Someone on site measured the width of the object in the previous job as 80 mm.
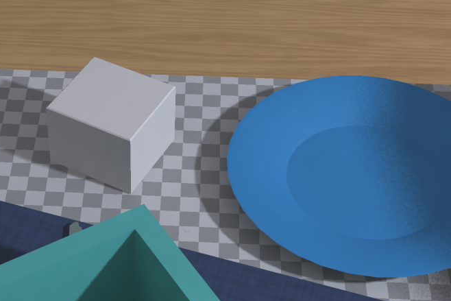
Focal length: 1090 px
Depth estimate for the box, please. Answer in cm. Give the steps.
Physical span: about 8.5 cm
Endpoints: (54, 99), (168, 146)
Apparent span = sqrt((168 - 54)^2 + (146 - 99)^2) = 123 px
Depth = focal length * physical span / apparent span = 1090 * 8.5 / 123 = 75.3 cm
